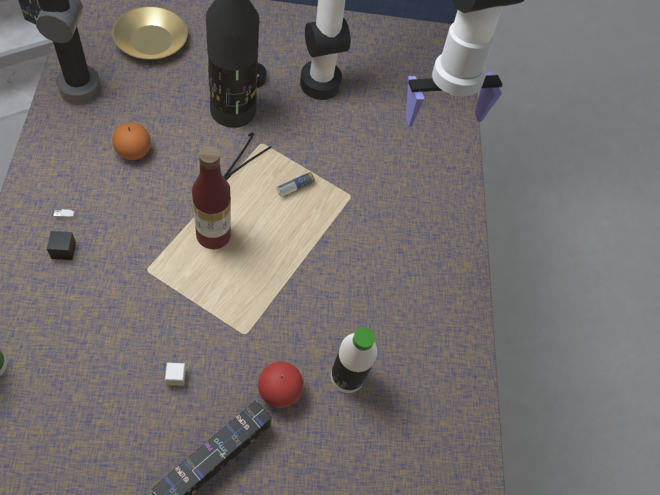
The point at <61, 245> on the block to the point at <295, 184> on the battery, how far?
0.411 m
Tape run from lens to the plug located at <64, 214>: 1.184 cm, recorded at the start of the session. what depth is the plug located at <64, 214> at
About 1.184 m, going by the photo. Is 1.184 cm a typo?
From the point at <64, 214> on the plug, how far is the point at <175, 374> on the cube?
0.356 m
